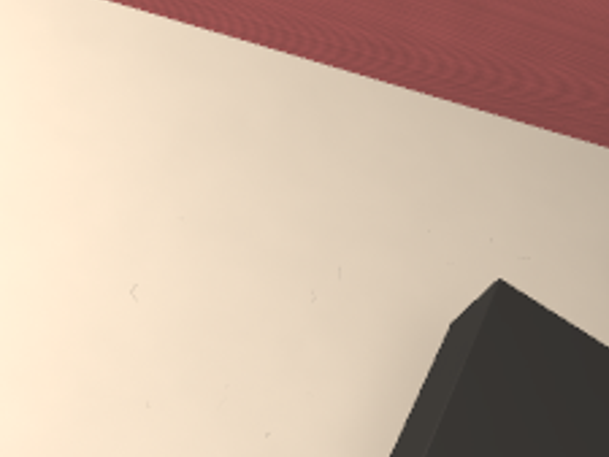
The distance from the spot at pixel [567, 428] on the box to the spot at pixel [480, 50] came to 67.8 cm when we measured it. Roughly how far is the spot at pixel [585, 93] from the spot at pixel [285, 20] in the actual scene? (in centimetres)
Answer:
43.2 cm
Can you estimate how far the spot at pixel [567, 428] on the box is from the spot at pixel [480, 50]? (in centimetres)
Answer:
67.8 cm
